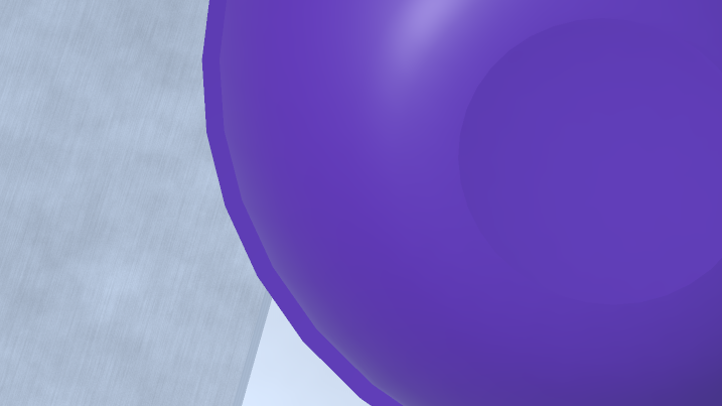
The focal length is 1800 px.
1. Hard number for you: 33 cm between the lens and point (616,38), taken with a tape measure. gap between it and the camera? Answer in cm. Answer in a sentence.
It's 33 cm, as stated.
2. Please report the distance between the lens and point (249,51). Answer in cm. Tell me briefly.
29 cm from the camera.
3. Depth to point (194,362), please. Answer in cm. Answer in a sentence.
It's 112.4 cm away.
